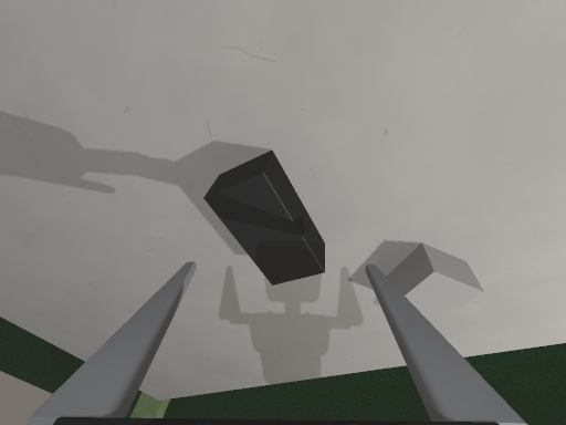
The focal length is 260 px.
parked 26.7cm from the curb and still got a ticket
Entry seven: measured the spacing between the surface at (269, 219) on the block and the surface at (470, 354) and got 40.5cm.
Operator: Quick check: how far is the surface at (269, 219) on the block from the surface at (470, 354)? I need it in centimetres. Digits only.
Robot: 40.5
